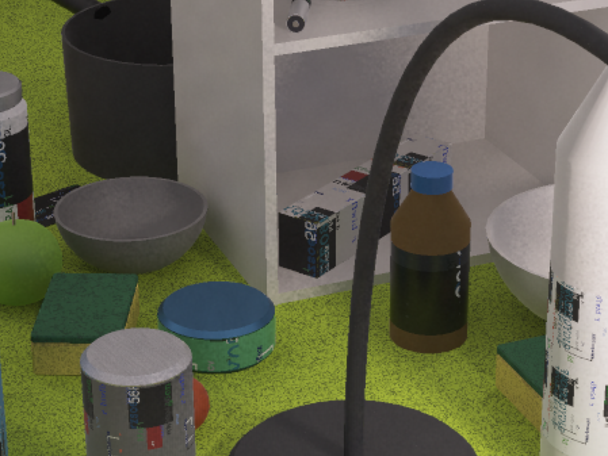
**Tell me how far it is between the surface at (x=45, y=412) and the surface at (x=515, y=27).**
Around 0.56 m.

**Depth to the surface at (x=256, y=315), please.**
The depth is 1.3 m.

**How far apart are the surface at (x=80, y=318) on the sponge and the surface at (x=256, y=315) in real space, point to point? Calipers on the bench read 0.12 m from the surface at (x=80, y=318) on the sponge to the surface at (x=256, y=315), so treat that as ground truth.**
I'll go with the given 0.12 m.

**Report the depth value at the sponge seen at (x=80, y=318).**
It's 1.24 m away.

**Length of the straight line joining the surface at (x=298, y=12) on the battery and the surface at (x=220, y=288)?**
Straight line: 0.2 m.

